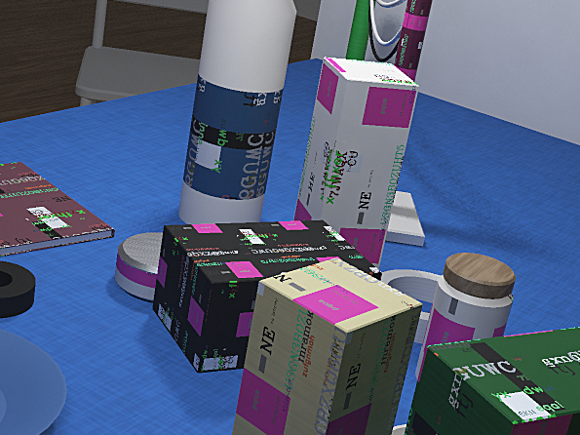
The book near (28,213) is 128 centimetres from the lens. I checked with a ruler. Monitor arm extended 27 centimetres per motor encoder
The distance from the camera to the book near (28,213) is 128 centimetres.
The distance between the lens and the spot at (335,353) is 70 centimetres.
